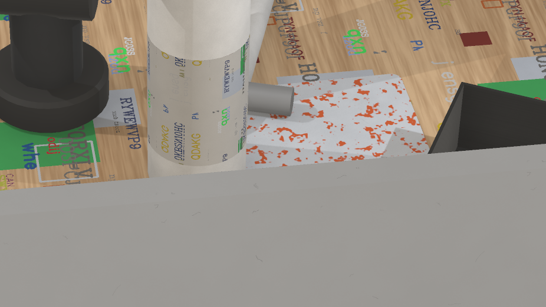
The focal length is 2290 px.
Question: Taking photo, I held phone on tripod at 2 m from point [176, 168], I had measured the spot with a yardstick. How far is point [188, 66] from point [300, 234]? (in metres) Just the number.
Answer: 0.71

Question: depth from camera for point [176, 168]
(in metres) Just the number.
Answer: 2

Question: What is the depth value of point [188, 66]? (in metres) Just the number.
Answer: 1.93

